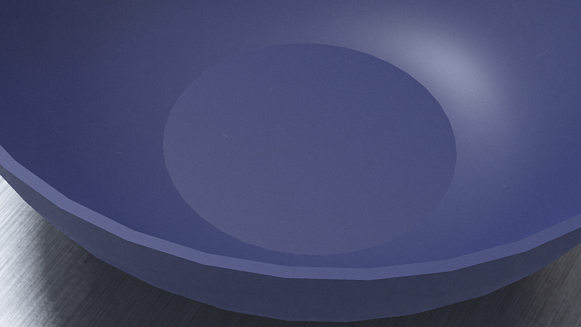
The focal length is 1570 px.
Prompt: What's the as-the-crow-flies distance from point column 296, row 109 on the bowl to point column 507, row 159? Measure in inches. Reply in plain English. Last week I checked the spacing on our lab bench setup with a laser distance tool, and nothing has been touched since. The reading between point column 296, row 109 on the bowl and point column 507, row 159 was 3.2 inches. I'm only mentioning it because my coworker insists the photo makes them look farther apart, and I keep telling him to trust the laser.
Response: Point column 296, row 109 on the bowl and point column 507, row 159 are 3.2 inches apart.

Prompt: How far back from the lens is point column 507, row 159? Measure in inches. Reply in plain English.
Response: Point column 507, row 159 sits 22.6 inches from the camera.

